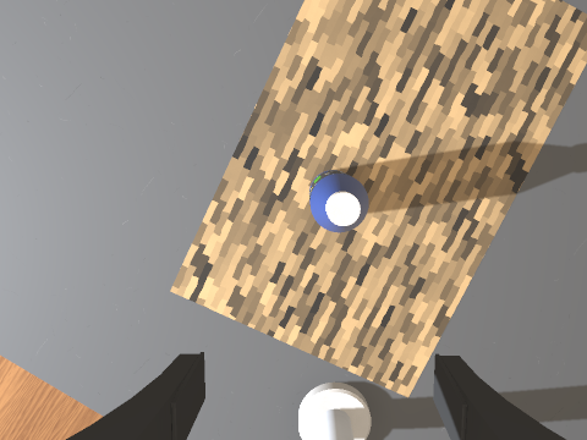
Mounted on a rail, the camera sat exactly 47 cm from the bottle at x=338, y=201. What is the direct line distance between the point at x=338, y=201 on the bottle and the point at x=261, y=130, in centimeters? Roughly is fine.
20

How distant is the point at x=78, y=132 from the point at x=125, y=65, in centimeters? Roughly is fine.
10

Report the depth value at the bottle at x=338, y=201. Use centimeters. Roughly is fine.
47

